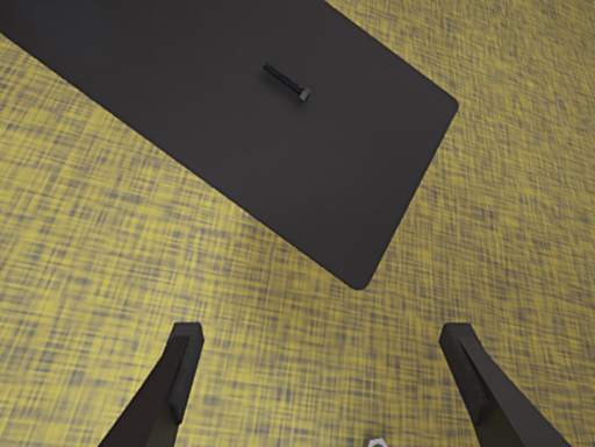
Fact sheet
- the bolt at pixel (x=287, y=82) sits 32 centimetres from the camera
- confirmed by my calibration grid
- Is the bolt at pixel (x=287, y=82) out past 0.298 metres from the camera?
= Yes.
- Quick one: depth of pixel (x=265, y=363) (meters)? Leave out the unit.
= 0.231
